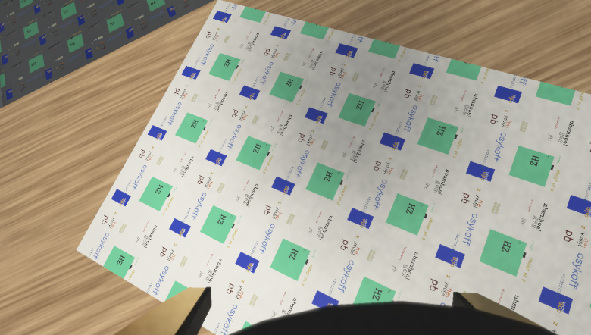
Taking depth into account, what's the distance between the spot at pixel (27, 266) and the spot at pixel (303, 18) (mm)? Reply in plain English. Roughly 258 millimetres in a straight line.
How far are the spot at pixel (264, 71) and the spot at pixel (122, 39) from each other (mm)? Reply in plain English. I get 1540 millimetres.
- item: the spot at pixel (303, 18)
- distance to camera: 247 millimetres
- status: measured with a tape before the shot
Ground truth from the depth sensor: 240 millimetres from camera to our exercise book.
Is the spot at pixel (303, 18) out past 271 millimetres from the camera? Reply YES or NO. NO
